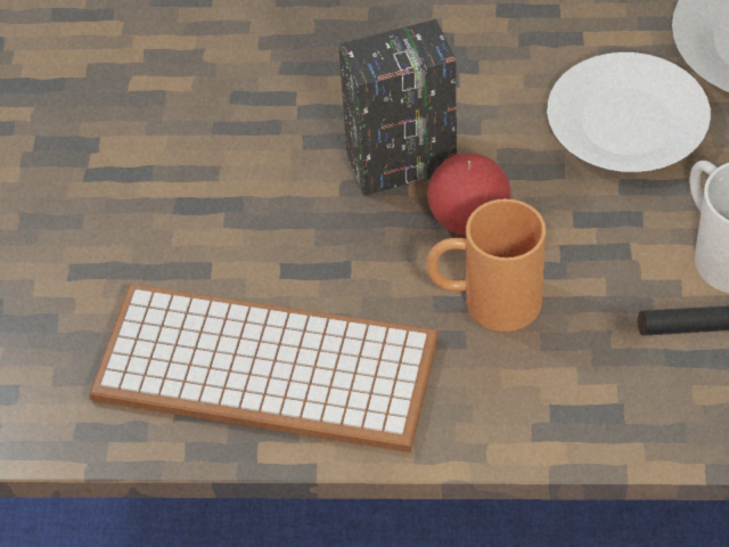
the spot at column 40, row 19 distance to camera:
7 feet.
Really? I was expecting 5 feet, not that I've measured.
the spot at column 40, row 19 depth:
7 feet.
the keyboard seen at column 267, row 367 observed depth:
6 feet.
